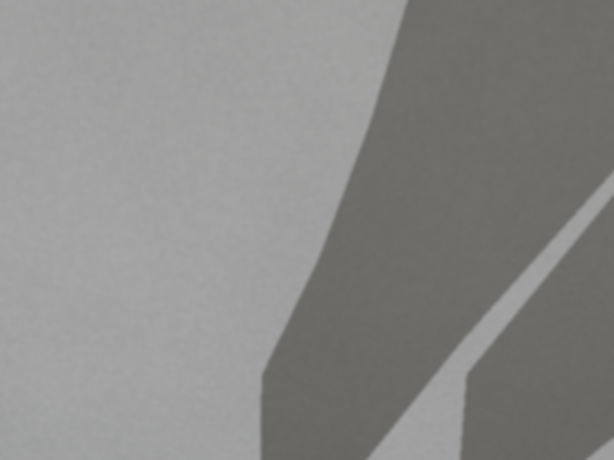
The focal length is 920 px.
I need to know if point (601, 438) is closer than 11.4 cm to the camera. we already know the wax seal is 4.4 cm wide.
Yes

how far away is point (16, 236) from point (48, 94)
1.3 cm

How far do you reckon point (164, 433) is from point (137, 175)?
2.5 cm

